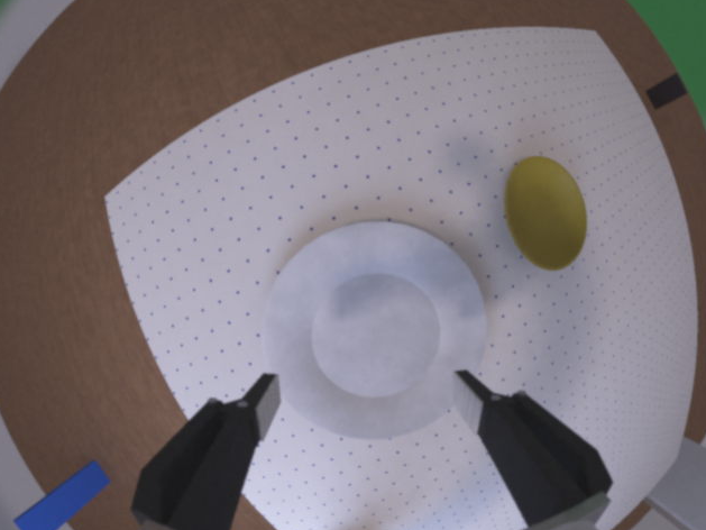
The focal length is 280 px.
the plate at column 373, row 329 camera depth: 26.3 cm
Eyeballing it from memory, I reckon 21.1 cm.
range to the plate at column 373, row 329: 26.3 cm
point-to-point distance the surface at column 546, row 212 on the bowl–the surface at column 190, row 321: 41.8 cm
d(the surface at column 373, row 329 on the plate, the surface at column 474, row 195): 17.2 cm
